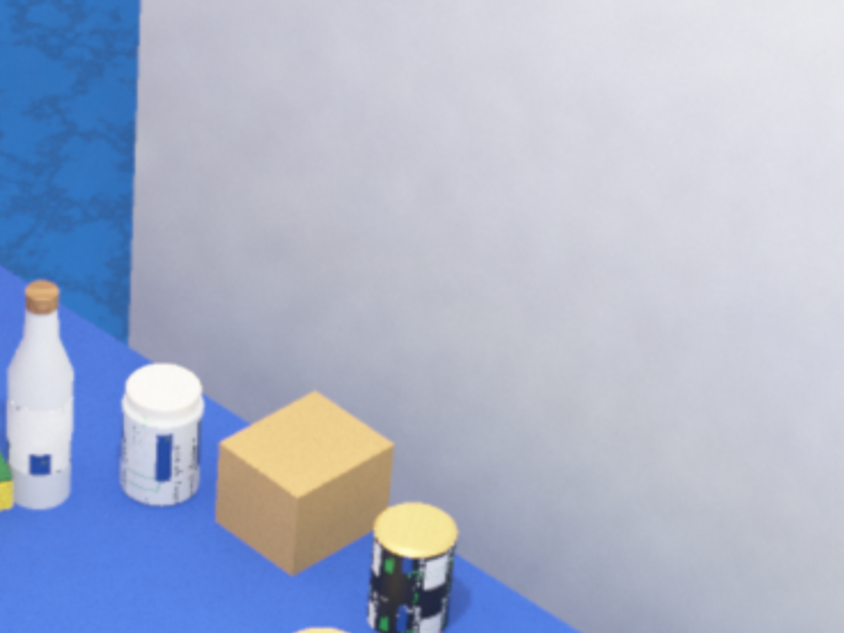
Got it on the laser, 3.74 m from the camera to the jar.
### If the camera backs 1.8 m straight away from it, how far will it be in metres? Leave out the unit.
5.54

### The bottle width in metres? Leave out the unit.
0.06

